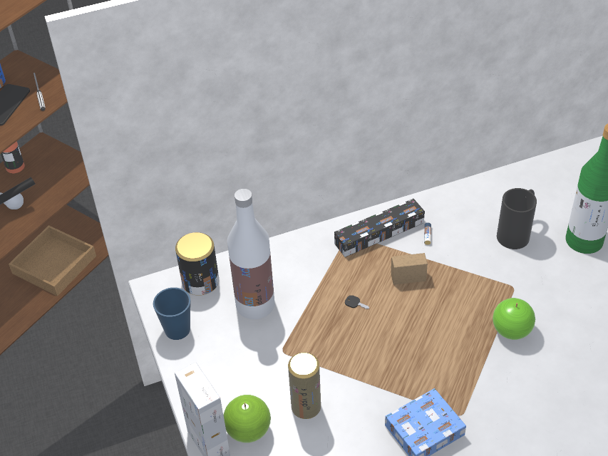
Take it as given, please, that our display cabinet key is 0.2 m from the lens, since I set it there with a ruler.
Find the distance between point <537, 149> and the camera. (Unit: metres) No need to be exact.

Approximately 2.6 m.

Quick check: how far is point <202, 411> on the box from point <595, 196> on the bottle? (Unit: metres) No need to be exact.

Approximately 0.8 m.

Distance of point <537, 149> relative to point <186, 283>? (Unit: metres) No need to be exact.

Approximately 1.1 m.

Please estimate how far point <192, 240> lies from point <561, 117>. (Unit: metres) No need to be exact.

Approximately 1.1 m.

